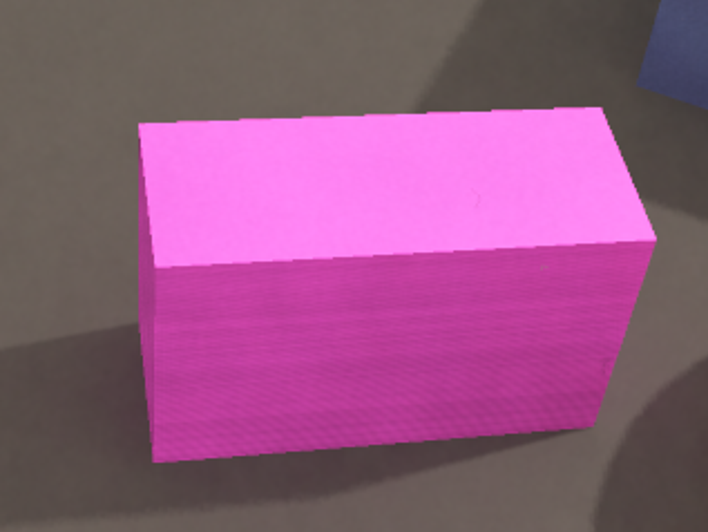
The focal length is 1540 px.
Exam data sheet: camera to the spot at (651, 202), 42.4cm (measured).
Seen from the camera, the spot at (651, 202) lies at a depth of 42.4cm.
